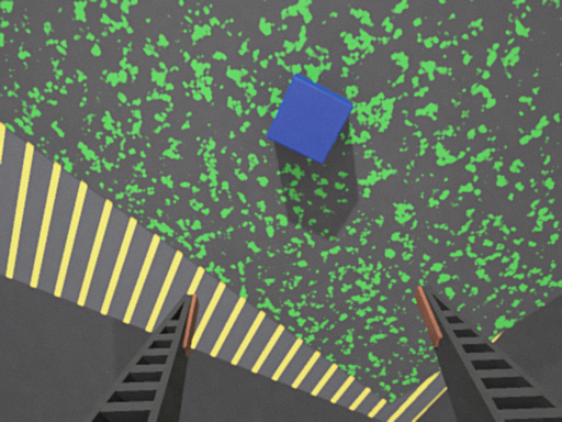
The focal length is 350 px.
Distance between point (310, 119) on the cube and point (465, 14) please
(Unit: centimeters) Roughly 11.3 cm
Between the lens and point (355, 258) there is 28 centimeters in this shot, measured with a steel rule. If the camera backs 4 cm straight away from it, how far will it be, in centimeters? 32 cm
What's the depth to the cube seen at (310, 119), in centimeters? Roughly 20 cm
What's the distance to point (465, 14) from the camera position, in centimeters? Roughly 20.7 cm
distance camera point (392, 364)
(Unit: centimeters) Roughly 32.4 cm
